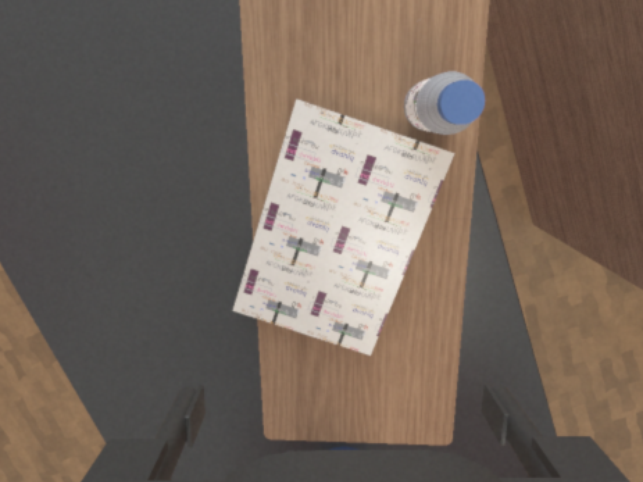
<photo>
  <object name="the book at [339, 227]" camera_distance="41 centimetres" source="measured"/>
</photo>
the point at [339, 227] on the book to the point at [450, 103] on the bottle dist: 17 centimetres
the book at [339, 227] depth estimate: 41 centimetres
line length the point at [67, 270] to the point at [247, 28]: 34 centimetres
